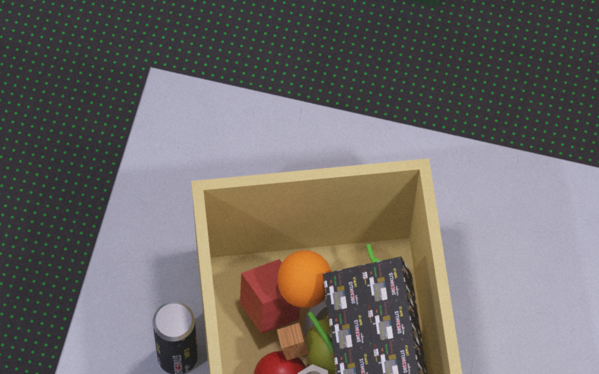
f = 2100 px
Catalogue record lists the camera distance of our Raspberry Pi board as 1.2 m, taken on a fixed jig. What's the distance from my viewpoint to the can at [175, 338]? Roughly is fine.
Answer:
2.6 m
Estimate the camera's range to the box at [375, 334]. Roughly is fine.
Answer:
2.6 m
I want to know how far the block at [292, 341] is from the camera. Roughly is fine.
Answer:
2.6 m
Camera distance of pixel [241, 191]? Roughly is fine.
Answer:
2.6 m
